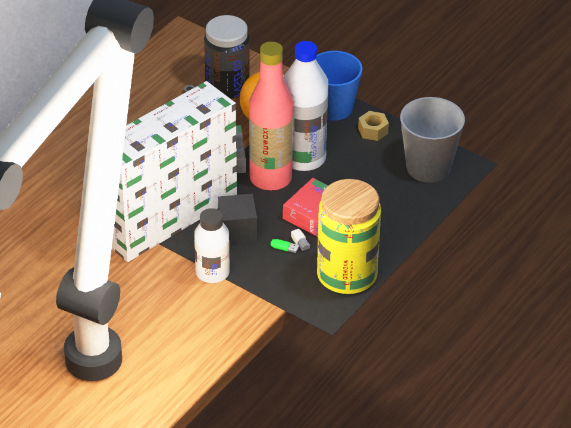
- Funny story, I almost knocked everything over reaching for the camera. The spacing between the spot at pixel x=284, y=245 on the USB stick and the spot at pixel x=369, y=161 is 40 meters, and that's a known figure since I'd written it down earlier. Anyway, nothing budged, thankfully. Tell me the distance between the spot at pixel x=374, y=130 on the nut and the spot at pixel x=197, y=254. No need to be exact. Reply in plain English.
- My estimate is 0.4 meters.
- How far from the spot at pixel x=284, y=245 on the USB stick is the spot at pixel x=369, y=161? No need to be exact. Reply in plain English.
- It looks closer to 0.2 meters, so I'd double-check that 40 meters.
